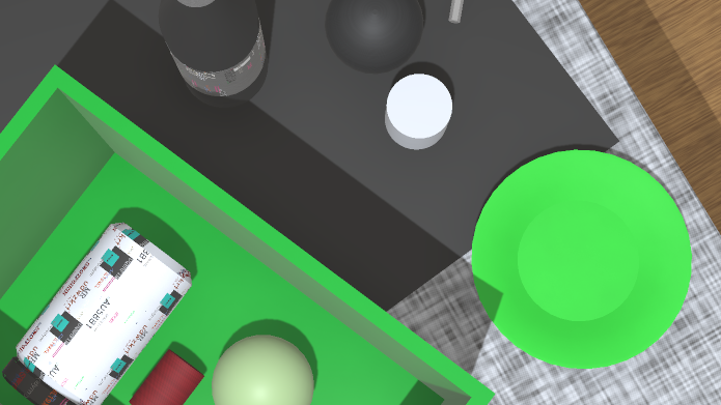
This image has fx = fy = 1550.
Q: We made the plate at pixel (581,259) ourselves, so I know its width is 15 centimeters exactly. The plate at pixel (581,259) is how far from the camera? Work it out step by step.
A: Physical size = 15.0 cm (from the question)
Edges: (472, 259), (691, 259)
Size in the image = 691 - 472 = 219 px
Depth = focal length * physical size / size in the image = 1550 * 15.0 / 219 = 106.2 cm
